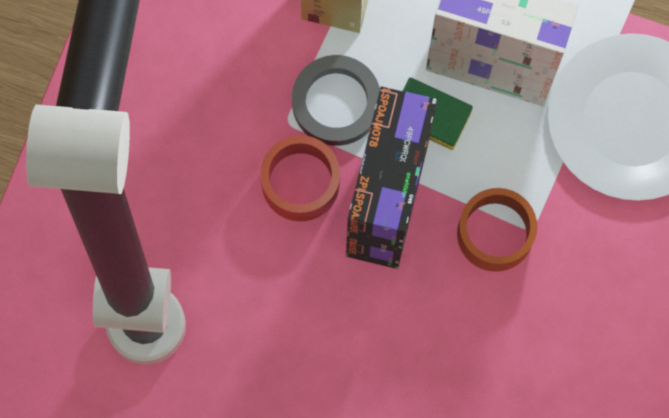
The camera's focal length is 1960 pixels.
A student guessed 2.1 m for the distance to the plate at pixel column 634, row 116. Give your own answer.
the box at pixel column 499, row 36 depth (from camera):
2.23 m
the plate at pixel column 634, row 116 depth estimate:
2.42 m
